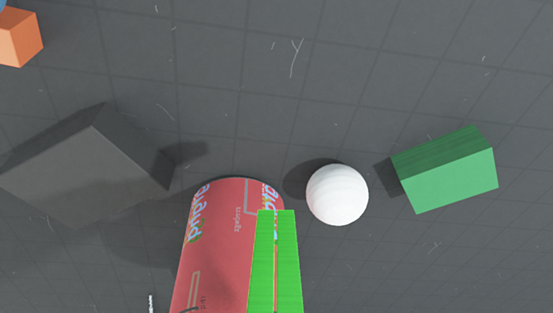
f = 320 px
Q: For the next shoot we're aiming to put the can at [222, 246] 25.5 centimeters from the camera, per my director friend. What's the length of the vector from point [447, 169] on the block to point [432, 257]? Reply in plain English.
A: Roughly 16.8 centimeters.
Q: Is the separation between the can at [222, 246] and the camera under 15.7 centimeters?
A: No.
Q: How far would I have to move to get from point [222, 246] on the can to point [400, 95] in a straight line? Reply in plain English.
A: About 14.2 centimeters, straight-line.
